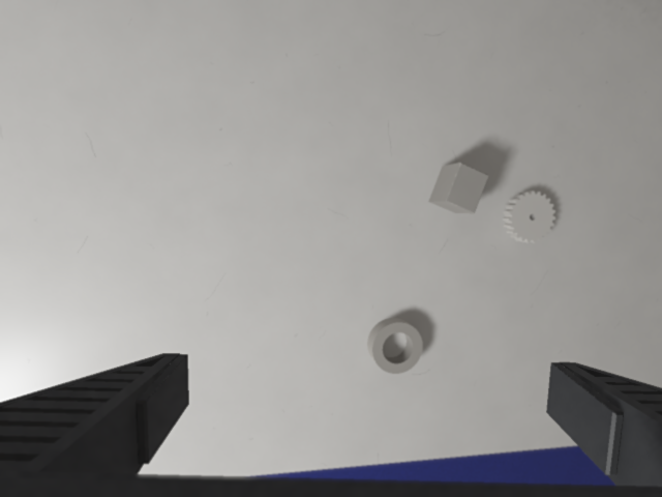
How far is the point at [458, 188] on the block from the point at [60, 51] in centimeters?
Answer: About 36.9 centimeters
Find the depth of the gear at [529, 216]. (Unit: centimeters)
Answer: About 45.2 centimeters
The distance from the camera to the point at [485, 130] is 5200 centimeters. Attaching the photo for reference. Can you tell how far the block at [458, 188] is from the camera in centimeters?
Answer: About 40.4 centimeters
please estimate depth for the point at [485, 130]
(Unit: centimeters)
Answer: I think there's been a mix-up: it looks like 44.6 centimeters, not 5200 centimeters.
